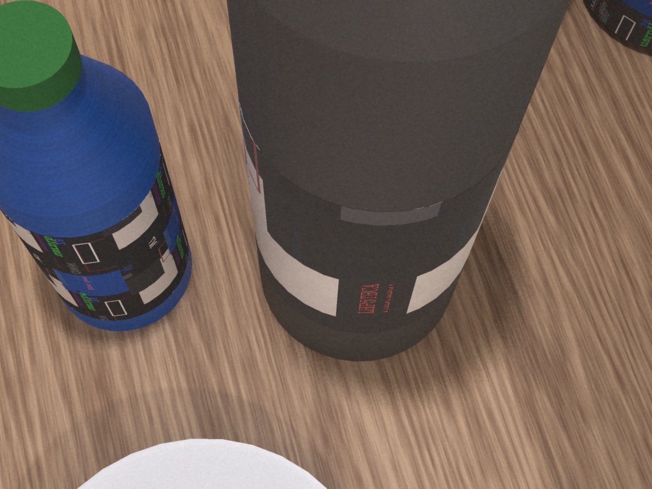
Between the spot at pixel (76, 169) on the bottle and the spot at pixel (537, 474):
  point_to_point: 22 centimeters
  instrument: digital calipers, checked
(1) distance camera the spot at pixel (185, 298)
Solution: The camera sees the spot at pixel (185, 298) at a depth of 42.1 centimeters.
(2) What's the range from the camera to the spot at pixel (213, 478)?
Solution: Along the camera's viewing axis, the spot at pixel (213, 478) is 38 centimeters out.
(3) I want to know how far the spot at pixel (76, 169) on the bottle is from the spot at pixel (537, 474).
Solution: Taking depth into account, the spot at pixel (76, 169) on the bottle and the spot at pixel (537, 474) are 22 centimeters apart.
